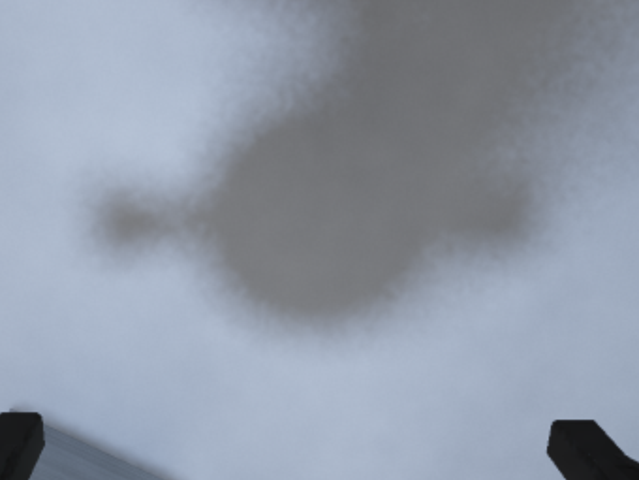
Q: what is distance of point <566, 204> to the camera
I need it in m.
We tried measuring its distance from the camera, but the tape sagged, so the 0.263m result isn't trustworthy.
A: 0.217m.
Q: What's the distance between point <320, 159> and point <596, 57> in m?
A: 0.081m.
